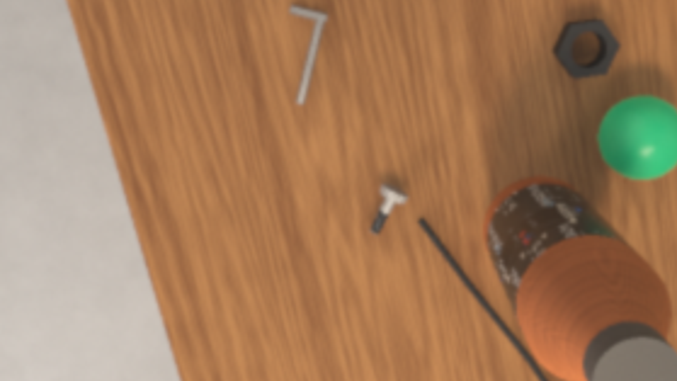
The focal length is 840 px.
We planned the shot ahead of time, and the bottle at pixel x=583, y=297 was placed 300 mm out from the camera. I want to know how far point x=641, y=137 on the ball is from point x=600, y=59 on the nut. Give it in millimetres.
45 mm

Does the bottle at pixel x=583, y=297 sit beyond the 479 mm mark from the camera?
no

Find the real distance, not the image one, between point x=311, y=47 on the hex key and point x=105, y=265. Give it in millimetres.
807 mm

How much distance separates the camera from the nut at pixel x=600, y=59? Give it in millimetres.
400 mm

